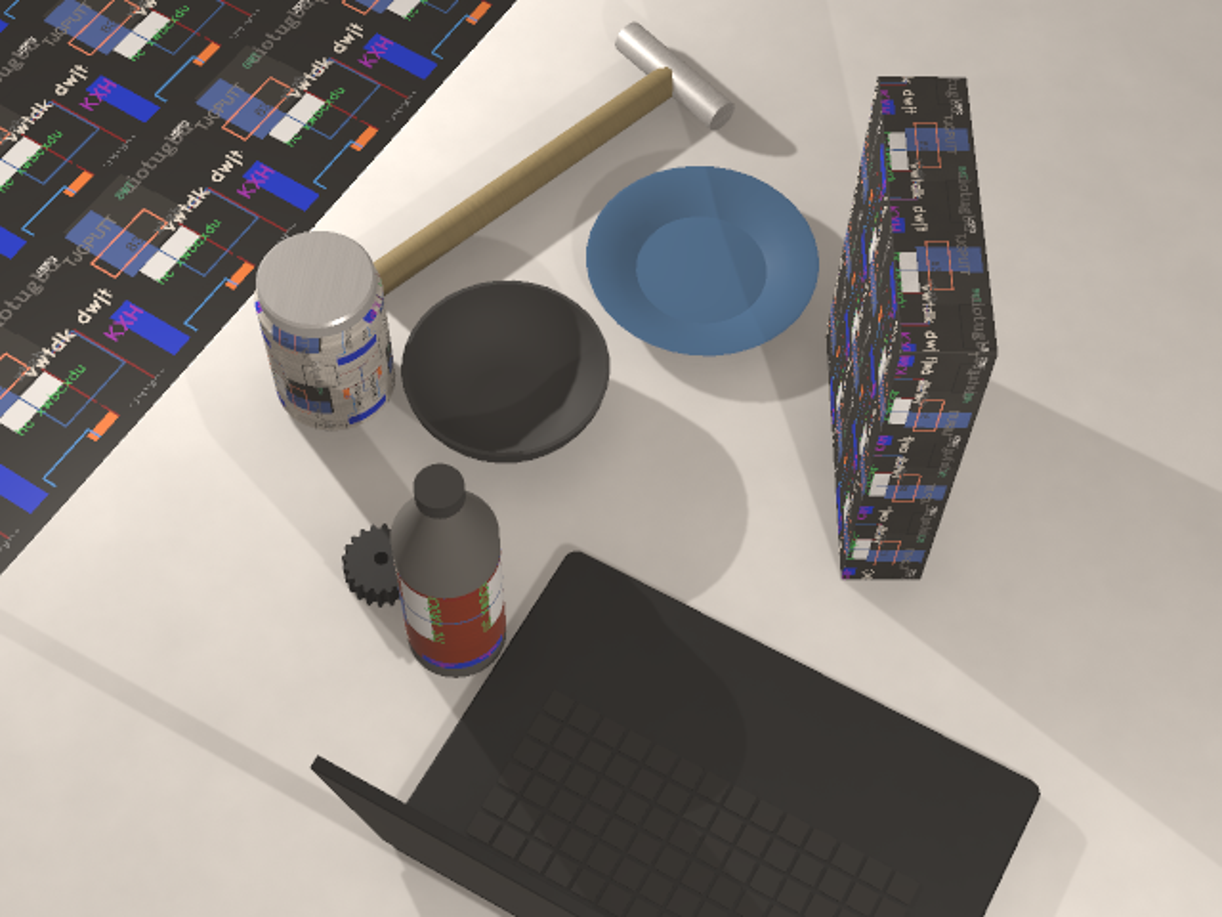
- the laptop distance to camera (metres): 1.2
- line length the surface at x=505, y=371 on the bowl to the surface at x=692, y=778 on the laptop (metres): 0.3
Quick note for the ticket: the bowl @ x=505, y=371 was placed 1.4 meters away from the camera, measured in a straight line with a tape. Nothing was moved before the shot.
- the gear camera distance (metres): 1.3
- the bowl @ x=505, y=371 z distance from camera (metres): 1.4
